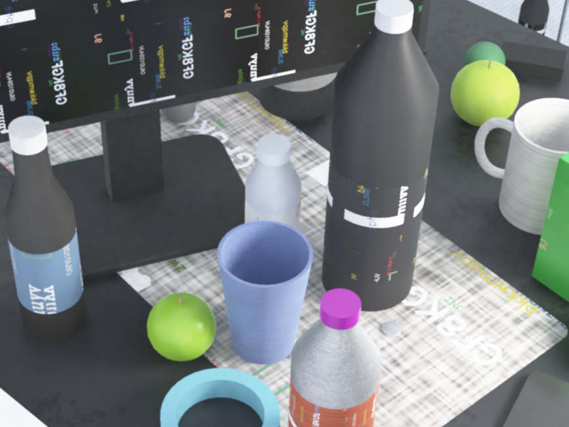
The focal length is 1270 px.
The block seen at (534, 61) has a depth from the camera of 1.457 meters.
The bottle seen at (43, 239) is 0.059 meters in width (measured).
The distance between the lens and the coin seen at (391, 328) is 1.178 meters.
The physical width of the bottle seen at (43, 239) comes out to 0.059 meters.
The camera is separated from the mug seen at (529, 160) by 1.22 meters.
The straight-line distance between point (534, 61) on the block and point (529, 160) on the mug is 0.272 meters.
